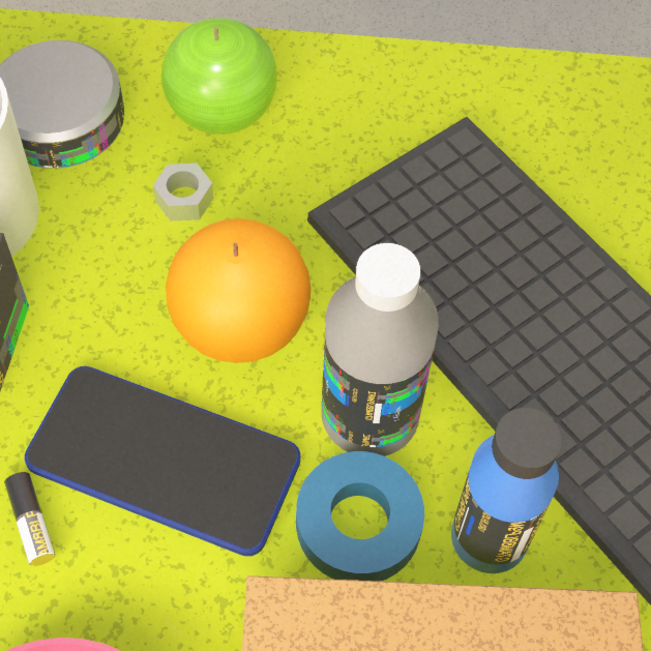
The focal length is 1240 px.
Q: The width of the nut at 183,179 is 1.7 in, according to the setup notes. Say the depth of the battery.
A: about 31.4 in
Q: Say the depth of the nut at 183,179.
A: about 37.4 in
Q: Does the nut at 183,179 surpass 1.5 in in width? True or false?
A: true
